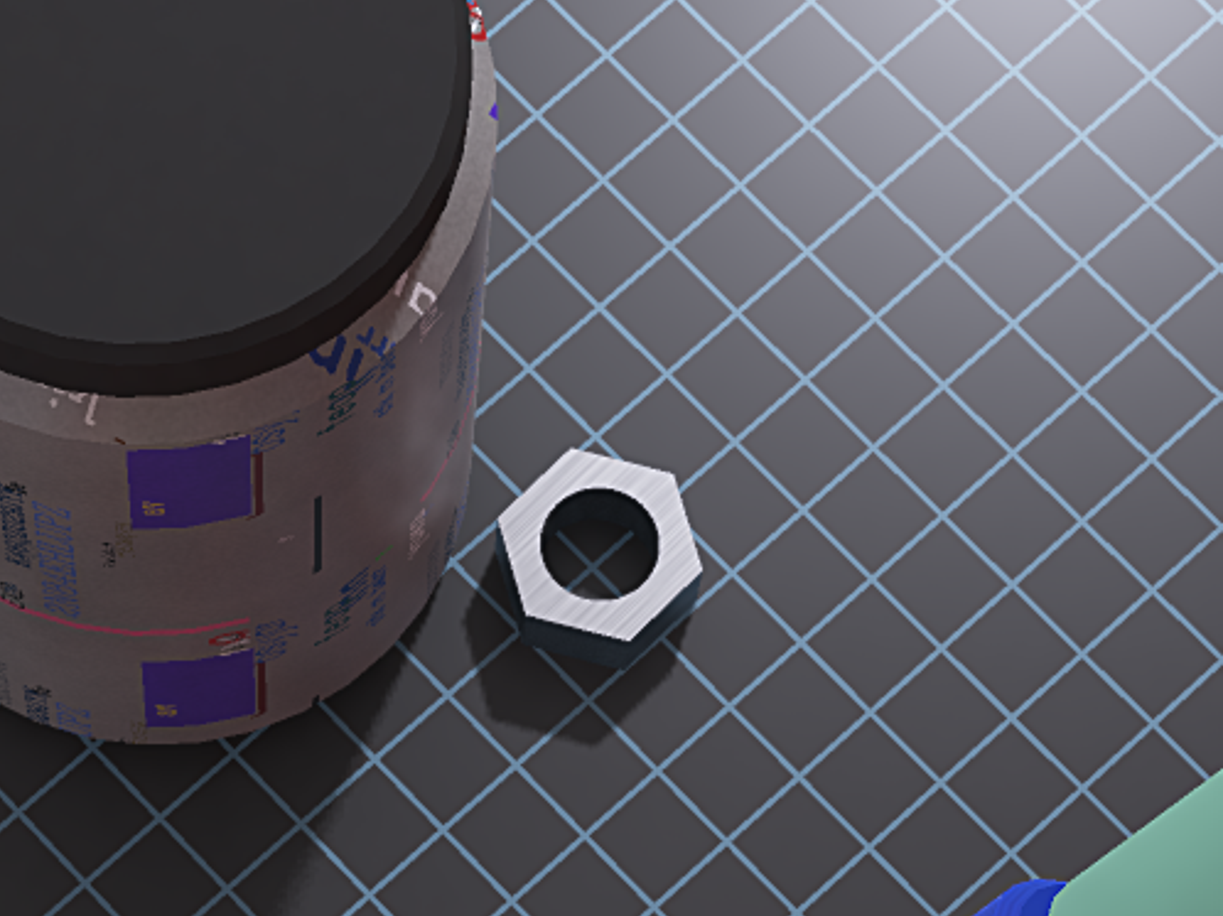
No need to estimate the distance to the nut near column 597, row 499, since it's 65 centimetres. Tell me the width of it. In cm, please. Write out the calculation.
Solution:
Distance = 65.0 cm, as given
Edge pixels: (496, 534), (699, 584)
Size in the image = sqrt((699 - 496)**2 + (584 - 534)**2) = 209 px
Focal length ~ 6300 px
Real size = distance * size in the image / focal length = 65.0 * 209 / 6300 = 2.2 cm
